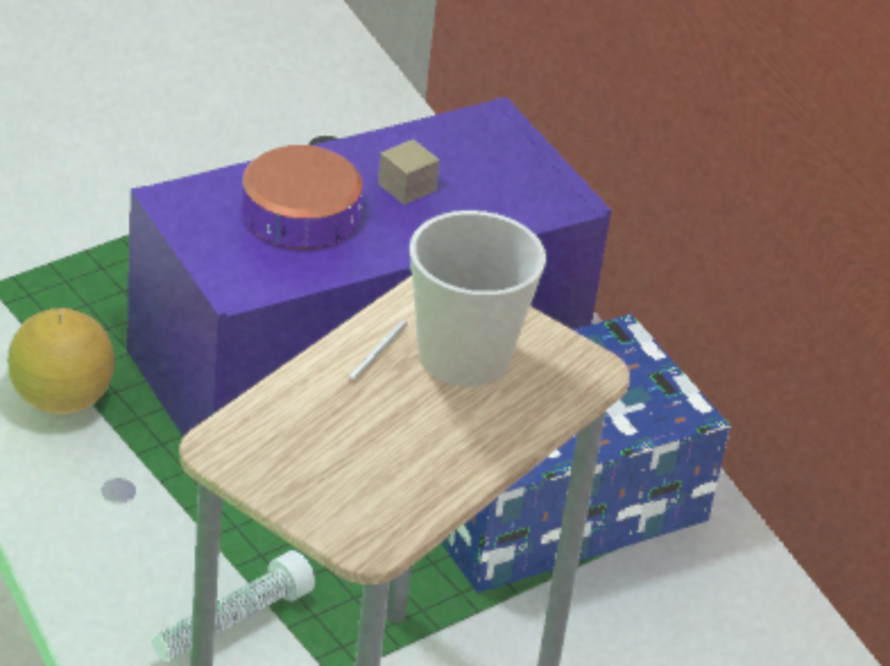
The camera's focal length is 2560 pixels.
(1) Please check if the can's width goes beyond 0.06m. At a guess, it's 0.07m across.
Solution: yes
